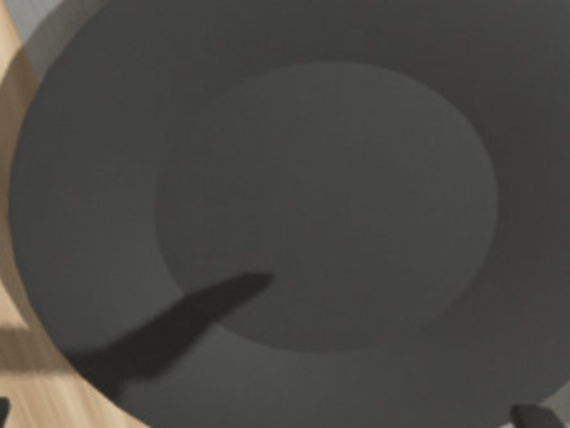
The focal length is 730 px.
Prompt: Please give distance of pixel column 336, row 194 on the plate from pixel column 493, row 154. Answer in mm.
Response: Approximately 42 millimeters

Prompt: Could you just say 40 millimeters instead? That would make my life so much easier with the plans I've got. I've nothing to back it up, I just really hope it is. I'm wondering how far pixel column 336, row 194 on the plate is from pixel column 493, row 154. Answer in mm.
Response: Approximately 42 millimeters

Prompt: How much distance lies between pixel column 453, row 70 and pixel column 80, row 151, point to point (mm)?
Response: Approximately 94 millimeters

